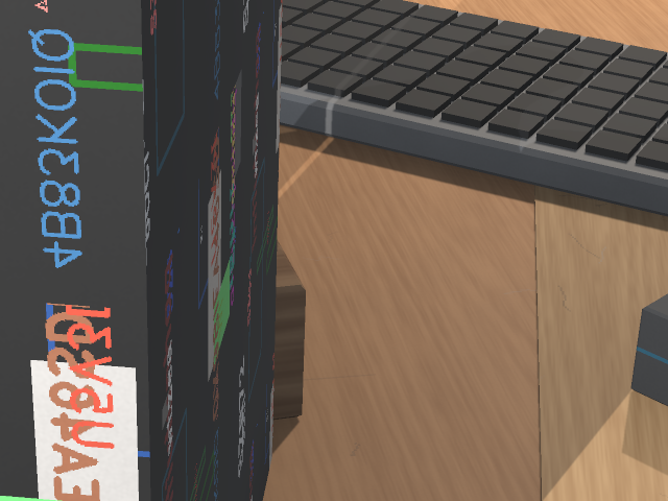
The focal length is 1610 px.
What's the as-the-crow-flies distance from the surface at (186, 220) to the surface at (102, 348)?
approx 3.3 cm
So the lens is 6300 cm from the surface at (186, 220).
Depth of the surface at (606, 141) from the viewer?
Close to 58.7 cm.
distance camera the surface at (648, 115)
It's roughly 61.1 cm from the lens.
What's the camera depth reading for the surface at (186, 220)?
I think there's been a mix-up: it looks like 25.4 cm, not 6300 cm.
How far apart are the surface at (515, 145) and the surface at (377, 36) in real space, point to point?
Looks like 12 cm.
